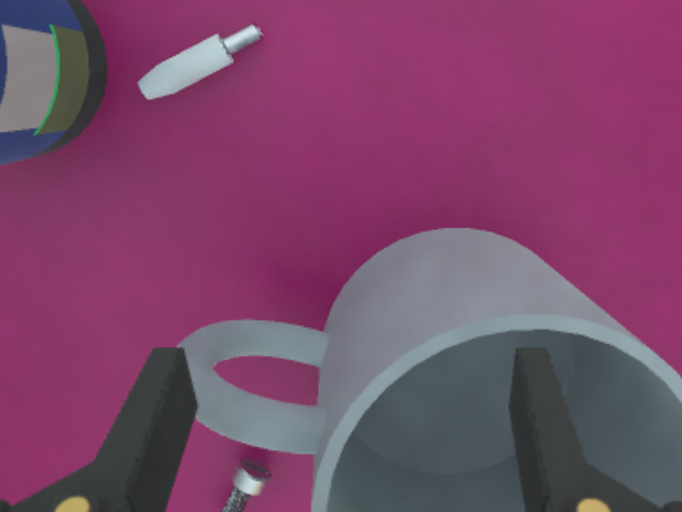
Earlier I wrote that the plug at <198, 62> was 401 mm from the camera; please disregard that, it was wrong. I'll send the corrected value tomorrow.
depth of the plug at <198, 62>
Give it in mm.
191

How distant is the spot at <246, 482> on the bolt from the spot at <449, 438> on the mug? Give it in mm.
65

